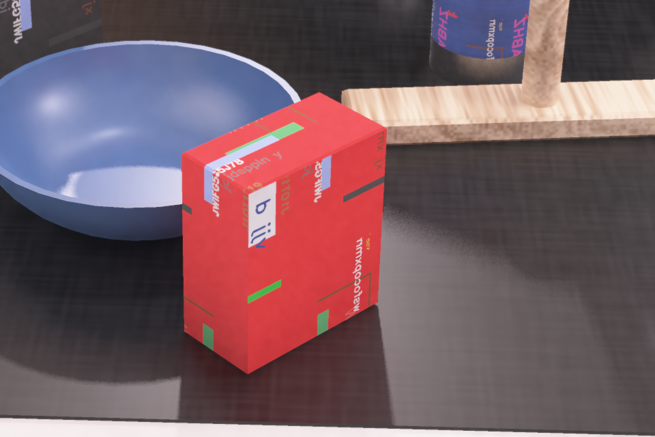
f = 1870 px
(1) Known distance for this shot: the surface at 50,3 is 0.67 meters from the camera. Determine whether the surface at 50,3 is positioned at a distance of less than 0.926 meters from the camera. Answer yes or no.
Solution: yes
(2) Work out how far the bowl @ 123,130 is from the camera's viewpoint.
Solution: approx. 0.644 meters
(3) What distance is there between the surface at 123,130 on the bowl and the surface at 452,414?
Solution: approx. 0.179 meters
